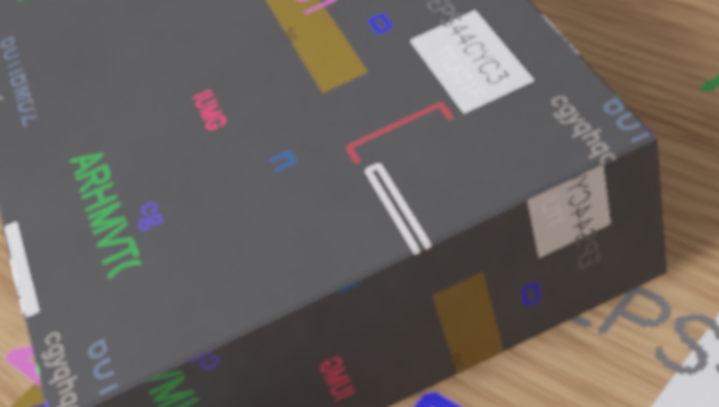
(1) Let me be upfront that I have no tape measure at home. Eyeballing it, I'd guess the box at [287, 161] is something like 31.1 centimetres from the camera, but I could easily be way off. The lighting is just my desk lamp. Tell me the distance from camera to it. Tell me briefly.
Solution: Depth: 26.7 centimetres.
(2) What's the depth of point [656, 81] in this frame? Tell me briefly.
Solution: Roughly 32.3 centimetres.
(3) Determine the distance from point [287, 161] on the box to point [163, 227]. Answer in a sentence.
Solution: That's roughly 3.2 centimetres.
